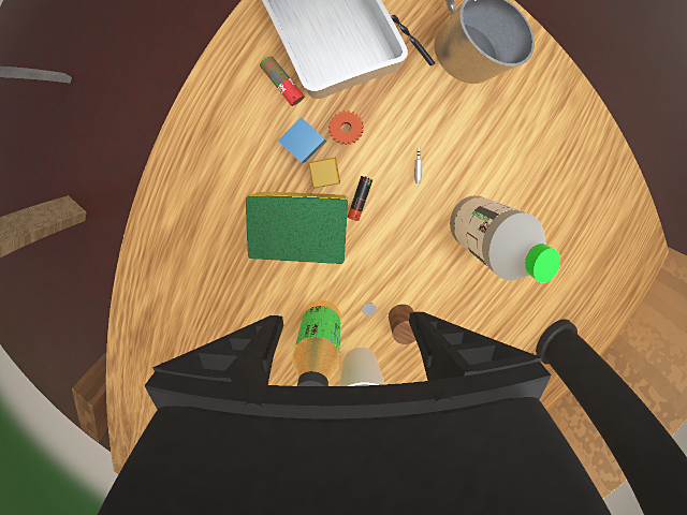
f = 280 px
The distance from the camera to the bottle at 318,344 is 10.9 inches.
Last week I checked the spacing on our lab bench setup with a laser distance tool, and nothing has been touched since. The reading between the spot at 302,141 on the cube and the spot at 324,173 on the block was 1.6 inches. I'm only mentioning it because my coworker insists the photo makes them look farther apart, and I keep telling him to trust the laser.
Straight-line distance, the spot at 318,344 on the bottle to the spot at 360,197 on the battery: 6.4 inches.
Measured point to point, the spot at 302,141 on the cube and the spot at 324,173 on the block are 1.6 inches apart.
